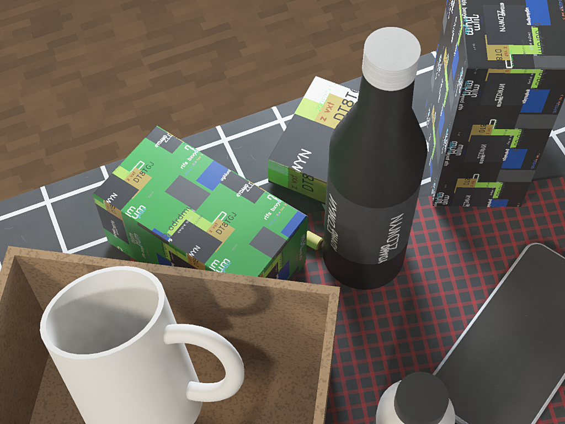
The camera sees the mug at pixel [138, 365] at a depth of 0.5m.
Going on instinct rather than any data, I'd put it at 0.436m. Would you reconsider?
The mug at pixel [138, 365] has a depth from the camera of 0.5m.
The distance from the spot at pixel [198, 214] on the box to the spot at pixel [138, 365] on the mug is 0.177m.
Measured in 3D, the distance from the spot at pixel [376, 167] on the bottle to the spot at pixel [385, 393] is 0.136m.
